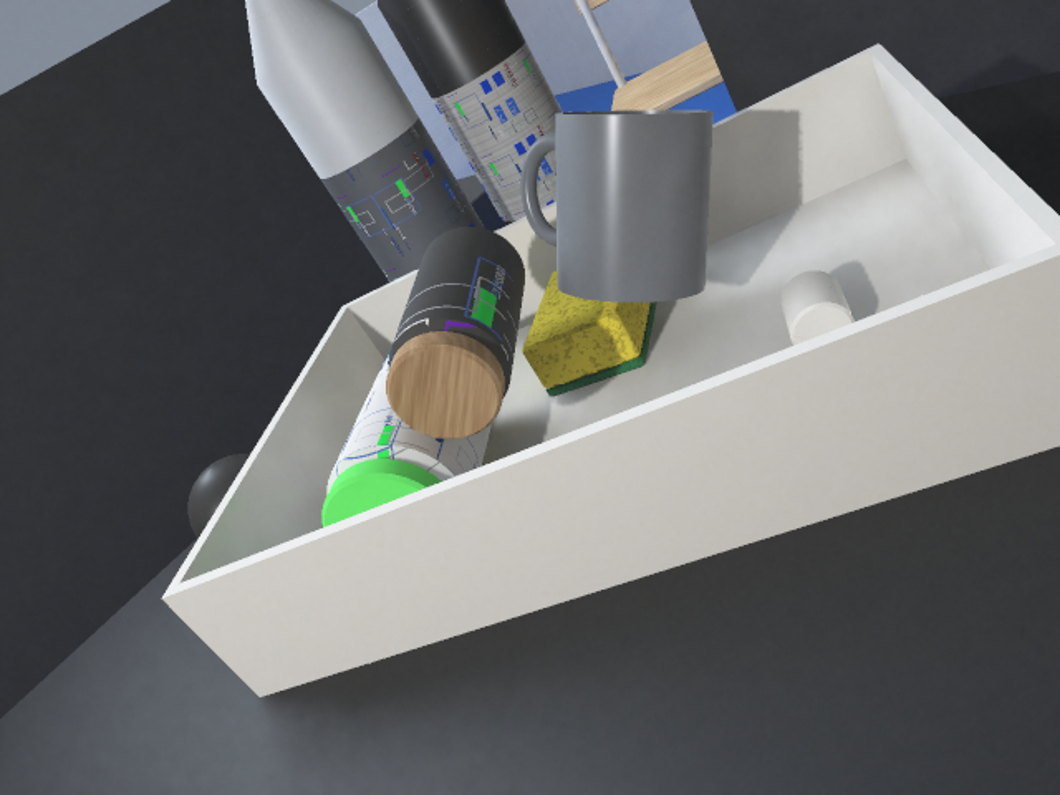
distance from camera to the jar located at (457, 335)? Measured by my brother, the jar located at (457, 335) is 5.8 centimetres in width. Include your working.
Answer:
Real span ≈ 5.8 cm (as stated)
Edges: (402, 314), (514, 351)
Span in the image = √((514 − 402)² + (351 − 314)²) = 118 px
Focal length ≈ 890 px
Distance from the camera = focal length × real span / span in the image = 890 × 5.8 / 118 = 43.7 cm
